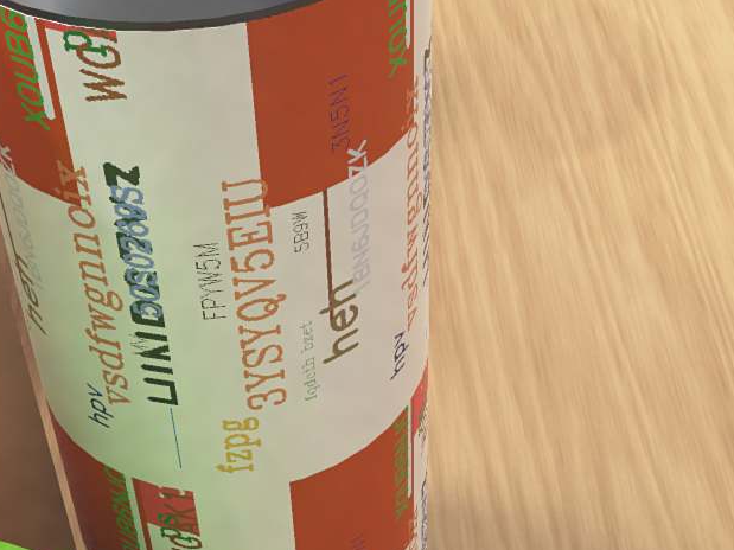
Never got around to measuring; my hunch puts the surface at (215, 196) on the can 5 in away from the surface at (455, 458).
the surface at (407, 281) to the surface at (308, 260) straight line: 0.8 in
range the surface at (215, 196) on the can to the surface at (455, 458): 4.9 in
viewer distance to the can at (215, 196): 5.8 in
